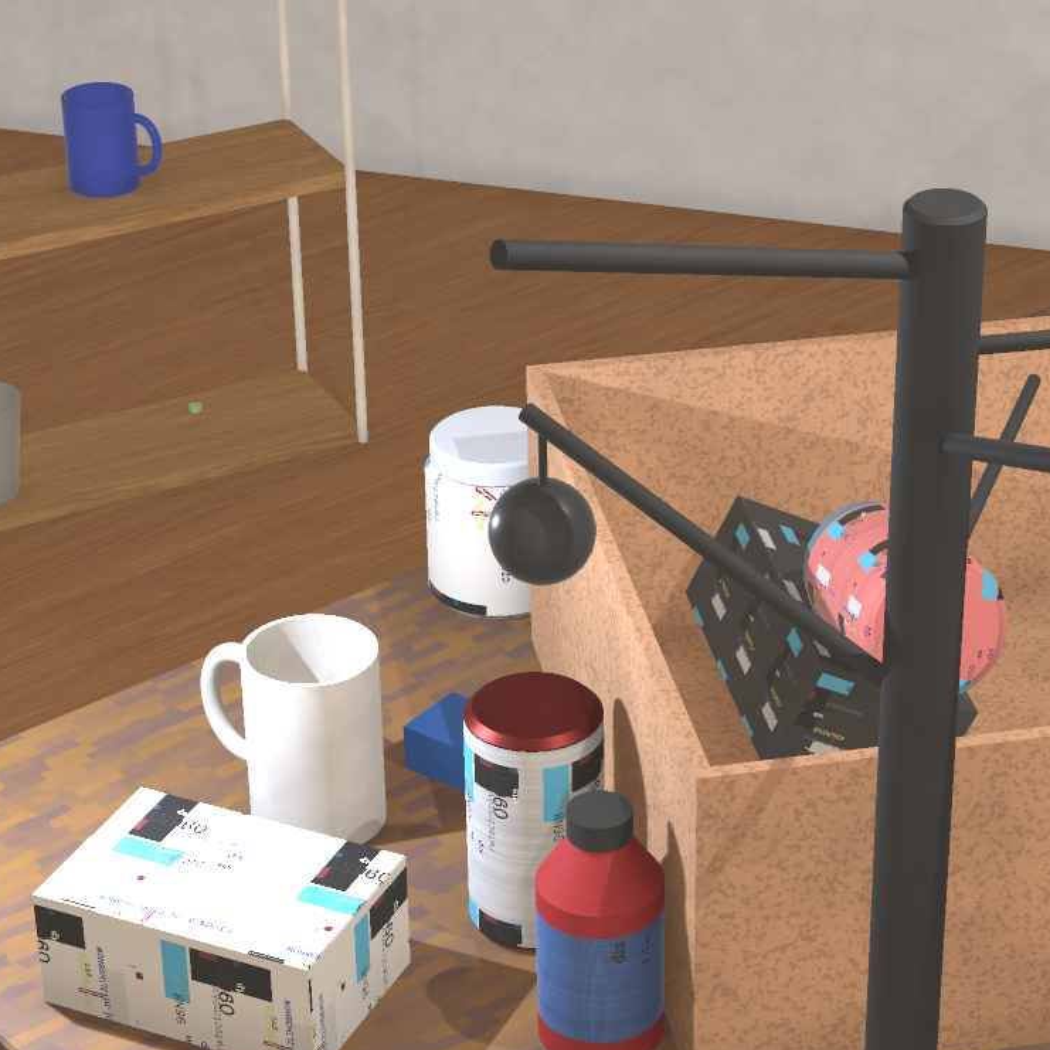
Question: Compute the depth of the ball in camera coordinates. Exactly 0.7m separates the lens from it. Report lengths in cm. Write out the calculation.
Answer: Depth ~ 70.0 cm (from the question)
No estimate is needed, so the answer is 70.0 cm.
